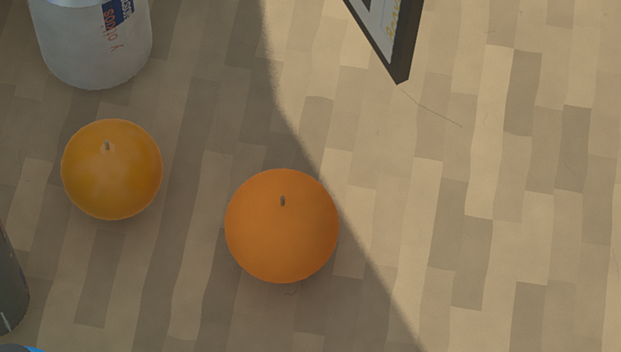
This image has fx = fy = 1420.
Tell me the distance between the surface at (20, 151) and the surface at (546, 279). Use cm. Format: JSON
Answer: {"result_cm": 34.5}
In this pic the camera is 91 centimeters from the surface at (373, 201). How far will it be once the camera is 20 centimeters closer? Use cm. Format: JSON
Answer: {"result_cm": 71}
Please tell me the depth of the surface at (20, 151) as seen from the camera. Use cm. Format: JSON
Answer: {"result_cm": 91.6}
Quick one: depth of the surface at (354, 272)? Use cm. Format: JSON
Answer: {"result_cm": 88.9}
